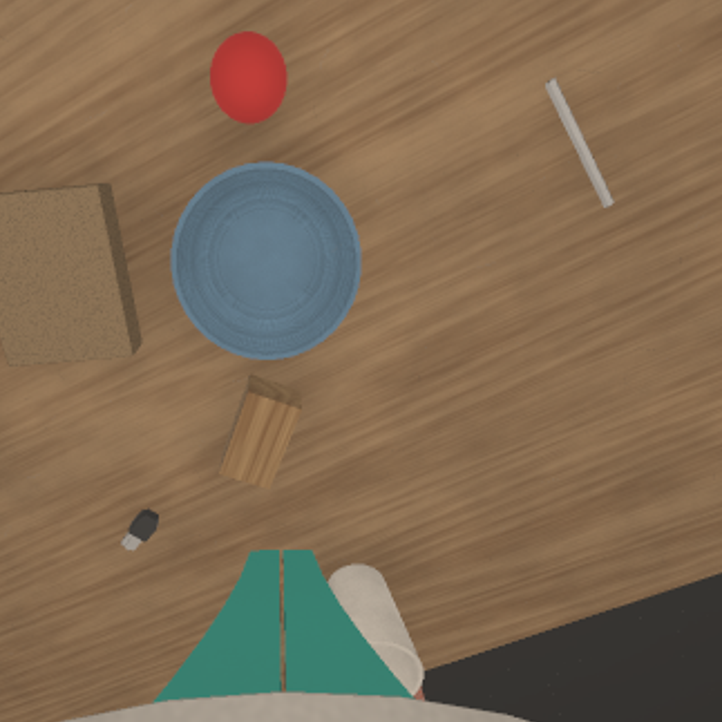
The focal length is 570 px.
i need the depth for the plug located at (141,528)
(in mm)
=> Around 395 millimeters.
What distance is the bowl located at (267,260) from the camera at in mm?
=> About 361 millimeters from the camera.
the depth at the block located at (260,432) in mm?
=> Approximately 364 millimeters.
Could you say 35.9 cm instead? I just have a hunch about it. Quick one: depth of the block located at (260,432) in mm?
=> Looks like 364 millimeters.
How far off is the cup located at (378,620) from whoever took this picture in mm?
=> Approximately 381 millimeters.
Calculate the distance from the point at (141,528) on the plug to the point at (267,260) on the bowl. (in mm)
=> approx 215 millimeters
